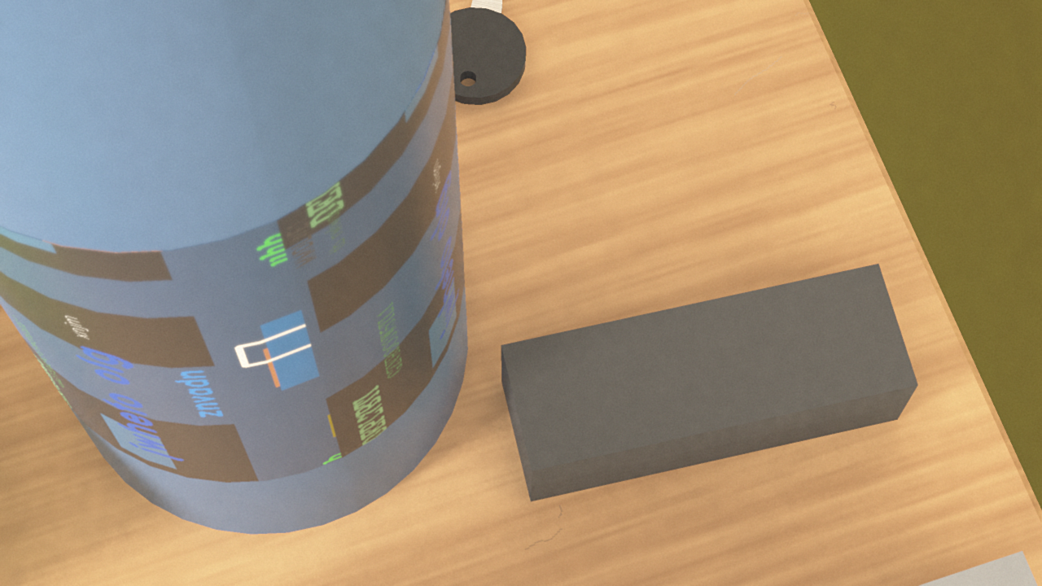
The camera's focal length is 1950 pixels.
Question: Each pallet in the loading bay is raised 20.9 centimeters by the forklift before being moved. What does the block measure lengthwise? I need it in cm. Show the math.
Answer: Depth ~ 40.6 cm
Opposite edges: (512, 424), (902, 337)
Size in the image = sqrt((902 - 512)**2 + (424 - 337)**2) = 400 px
Real size = depth * size in the image / focal length = 40.6 * 400 / 1950 = 8.3 cm
